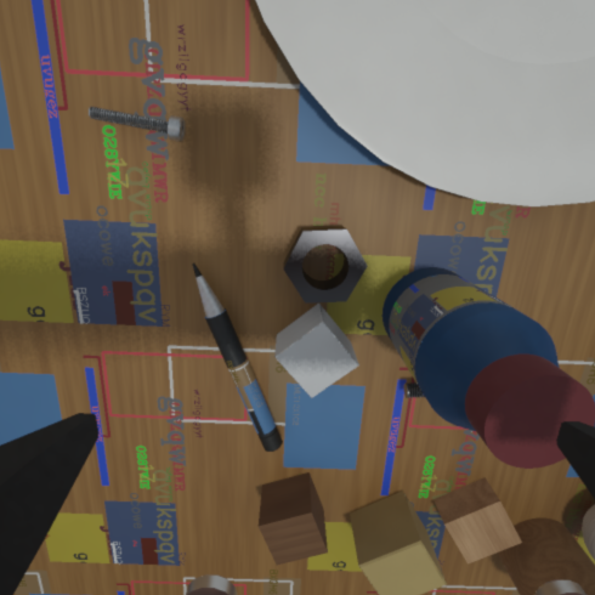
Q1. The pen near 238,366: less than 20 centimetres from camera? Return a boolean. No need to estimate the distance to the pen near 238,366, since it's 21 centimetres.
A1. false

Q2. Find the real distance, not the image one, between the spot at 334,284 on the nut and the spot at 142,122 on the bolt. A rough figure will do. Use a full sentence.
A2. The Euclidean distance from the spot at 334,284 on the nut to the spot at 142,122 on the bolt measures 12 centimetres.

